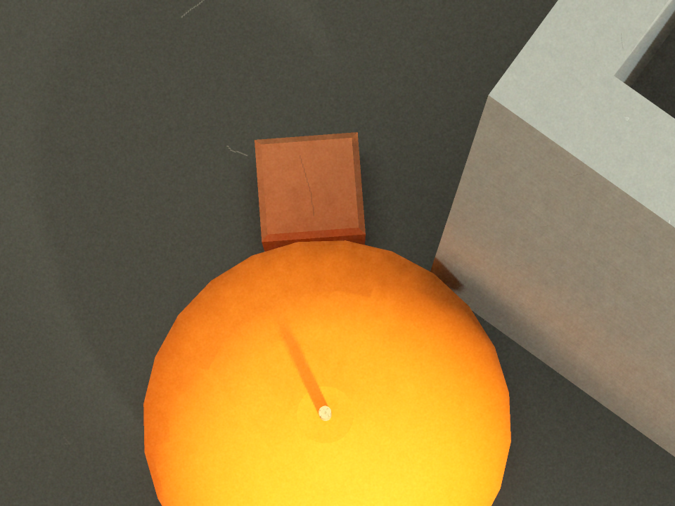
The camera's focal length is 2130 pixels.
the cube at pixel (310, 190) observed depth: 0.491 metres.
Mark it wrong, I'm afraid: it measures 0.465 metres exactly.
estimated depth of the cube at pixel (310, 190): 0.465 metres.
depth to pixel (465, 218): 0.378 metres.
